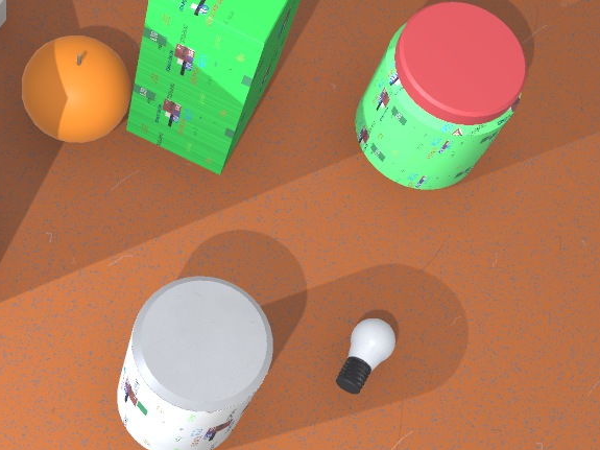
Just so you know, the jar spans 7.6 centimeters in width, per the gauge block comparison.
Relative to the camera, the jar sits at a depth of 65.7 centimeters.
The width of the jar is 7.6 centimeters.
